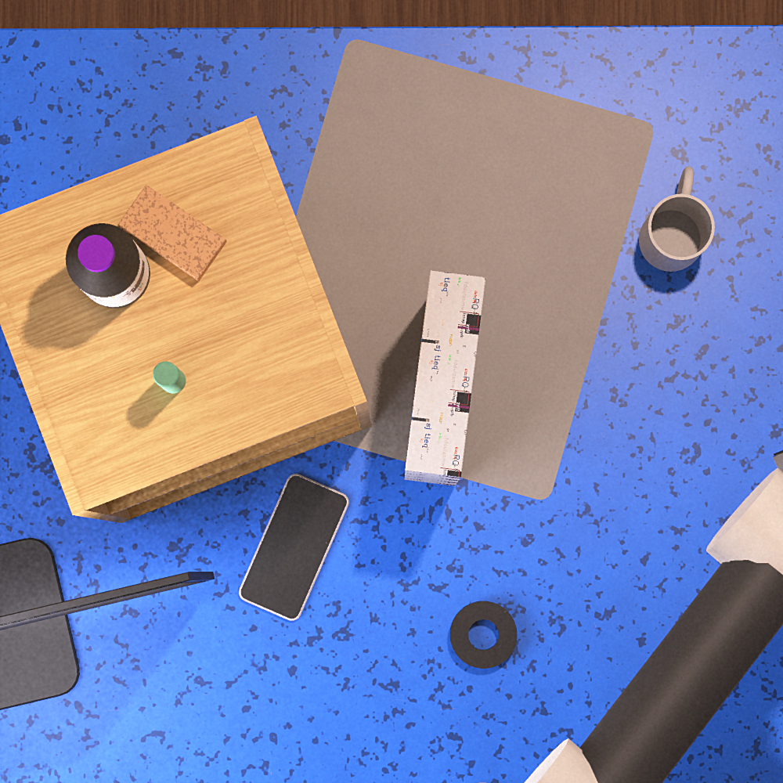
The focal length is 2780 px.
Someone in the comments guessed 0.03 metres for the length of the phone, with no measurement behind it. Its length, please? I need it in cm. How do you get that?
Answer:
Depth ≈ 292.9 cm
Edge pixels: (266, 610), (321, 484)
Size in pixels = √((321 − 266)² + (610 − 484)²) = 137 px
Physical size = depth × size in pixels / focal length = 292.9 × 137 / 2780 = 14.4 cm
